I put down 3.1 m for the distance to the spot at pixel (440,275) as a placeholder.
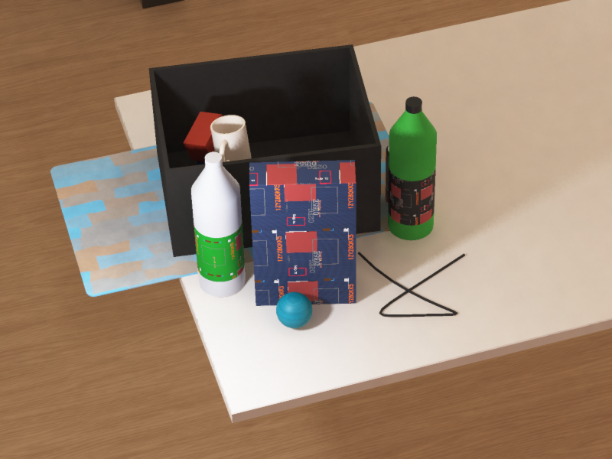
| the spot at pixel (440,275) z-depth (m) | 3.7 |
